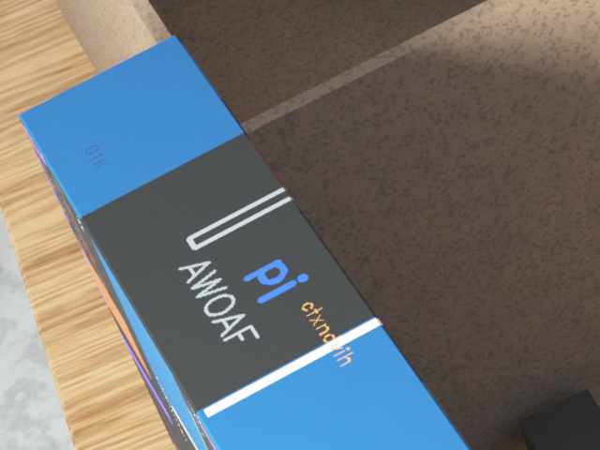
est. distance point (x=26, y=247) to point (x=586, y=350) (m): 0.297
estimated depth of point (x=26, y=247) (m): 1.107
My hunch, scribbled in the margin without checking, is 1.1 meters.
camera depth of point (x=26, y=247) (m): 1.107
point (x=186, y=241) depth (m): 0.678
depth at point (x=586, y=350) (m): 0.938
